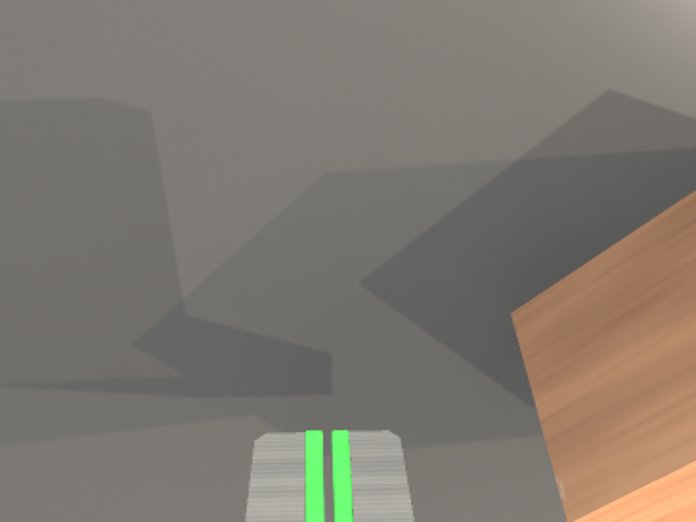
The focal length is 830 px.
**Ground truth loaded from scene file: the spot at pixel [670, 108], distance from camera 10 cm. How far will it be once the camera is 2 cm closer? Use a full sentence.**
That would be 8 cm.

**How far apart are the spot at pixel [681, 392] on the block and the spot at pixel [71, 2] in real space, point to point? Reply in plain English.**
Straight-line distance, the spot at pixel [681, 392] on the block to the spot at pixel [71, 2]: 7.9 cm.

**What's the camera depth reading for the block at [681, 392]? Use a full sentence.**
Relative to the camera, the block at [681, 392] sits at a depth of 9.3 cm.

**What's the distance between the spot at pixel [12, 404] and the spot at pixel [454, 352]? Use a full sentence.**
The vector from the spot at pixel [12, 404] to the spot at pixel [454, 352] has a length of 7 cm.

